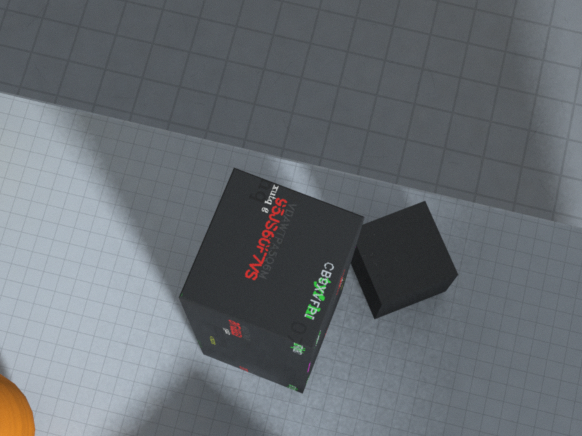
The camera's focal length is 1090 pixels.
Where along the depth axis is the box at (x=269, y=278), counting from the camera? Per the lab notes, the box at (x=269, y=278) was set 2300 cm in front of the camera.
That 2300 cm doesn't fit this picture. I'd estimate 53 cm.
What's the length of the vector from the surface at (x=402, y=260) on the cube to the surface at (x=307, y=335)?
Straight line: 17 cm.
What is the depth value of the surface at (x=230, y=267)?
Somewhere near 53 cm.
